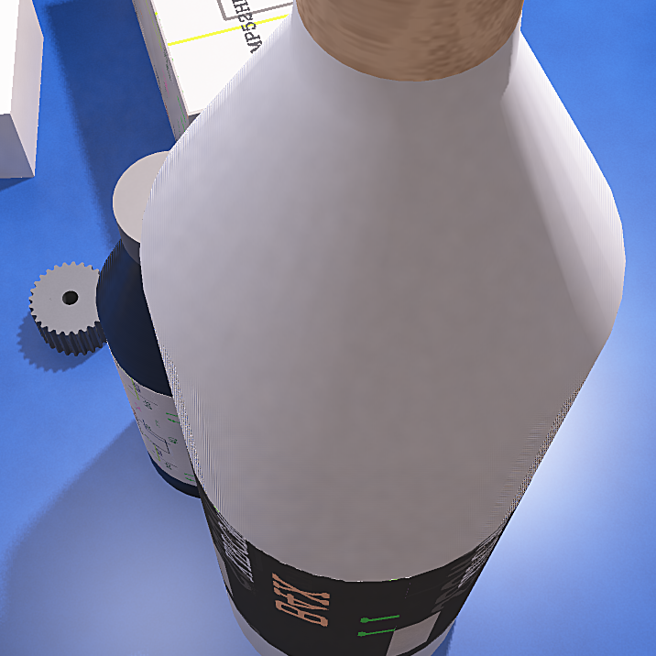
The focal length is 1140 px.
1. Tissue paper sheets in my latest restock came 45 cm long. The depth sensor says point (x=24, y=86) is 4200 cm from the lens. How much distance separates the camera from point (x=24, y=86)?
4200 cm can't be right. It looks like about 48 cm.
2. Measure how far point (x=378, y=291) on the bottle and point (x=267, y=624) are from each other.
Approx. 19.4 cm
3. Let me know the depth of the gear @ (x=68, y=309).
Approx. 44.1 cm
